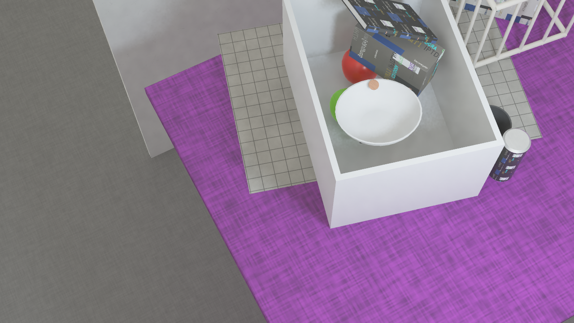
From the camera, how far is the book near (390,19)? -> The book near (390,19) is at a depth of 4.7 ft.
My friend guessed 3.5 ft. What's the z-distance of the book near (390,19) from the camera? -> The distance between the lens and the book near (390,19) is 4.7 ft.
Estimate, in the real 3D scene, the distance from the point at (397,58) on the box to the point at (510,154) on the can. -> Straight-line distance, the point at (397,58) on the box to the point at (510,154) on the can: 0.9 ft.
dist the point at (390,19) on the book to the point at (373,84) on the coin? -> In the real scene, the point at (390,19) on the book and the point at (373,84) on the coin are separated by 0.4 ft, point to point.
